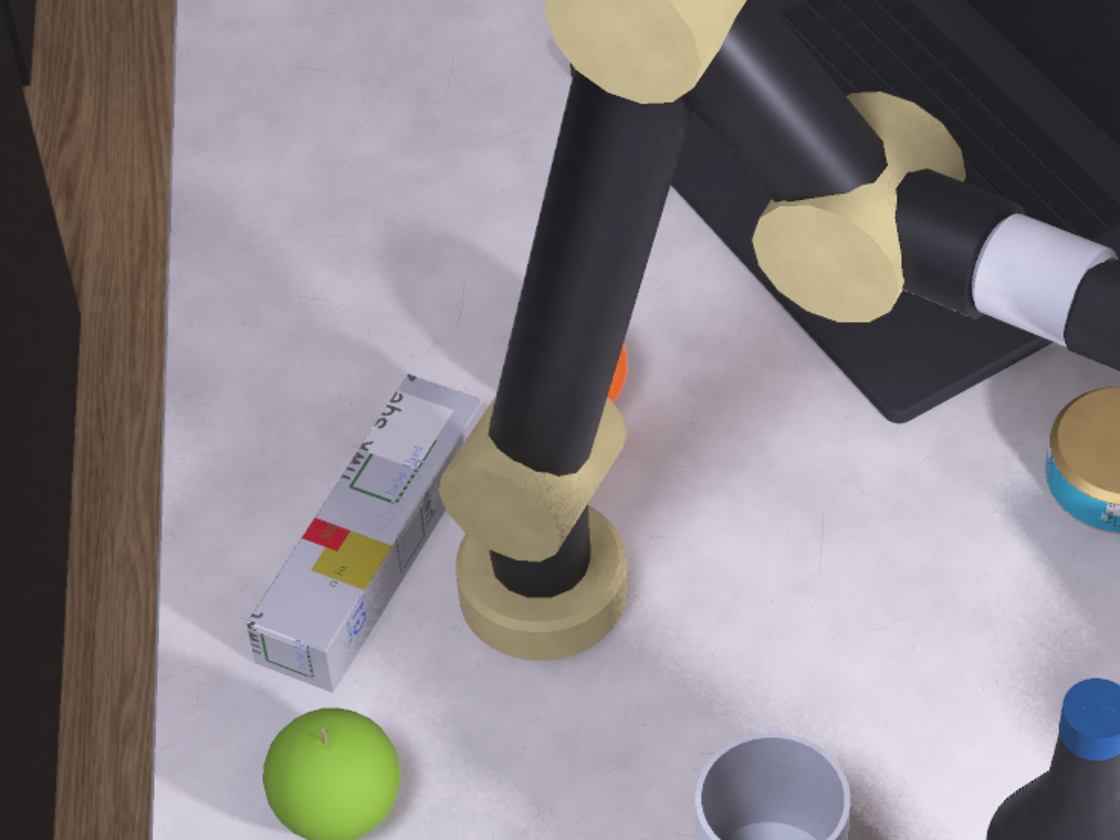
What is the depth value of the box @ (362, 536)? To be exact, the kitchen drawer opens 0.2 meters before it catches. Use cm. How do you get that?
True size ≈ 5.8 cm
Edge pixels: (324, 504), (414, 559)
Size in pixels = sqrt((414 - 324)^2 + (559 - 504)^2) = 105 px
Focal length ≈ 2950 px
Depth = focal length * true size / size in pixels = 2950 * 5.8 / 105 = 163.0 cm
